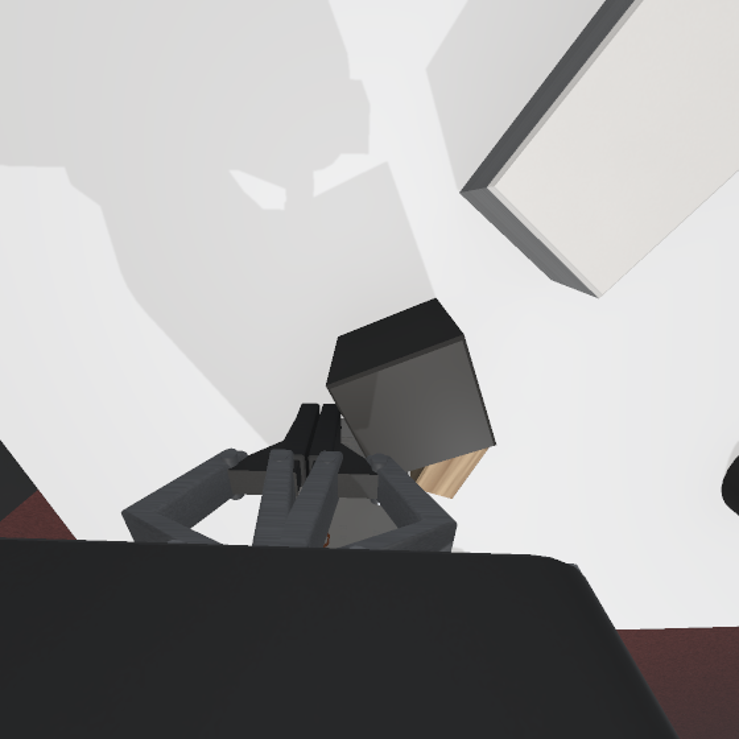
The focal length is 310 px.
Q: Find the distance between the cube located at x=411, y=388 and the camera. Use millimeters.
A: Roughly 98 mm from the viewpoint.
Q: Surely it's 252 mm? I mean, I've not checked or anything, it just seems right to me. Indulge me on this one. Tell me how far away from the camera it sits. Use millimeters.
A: I'd estimate 98 mm.
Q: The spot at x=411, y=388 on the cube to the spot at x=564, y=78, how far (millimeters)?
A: About 92 mm apart.
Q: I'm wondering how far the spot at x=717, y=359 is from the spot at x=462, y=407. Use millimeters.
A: The distance is about 138 mm.
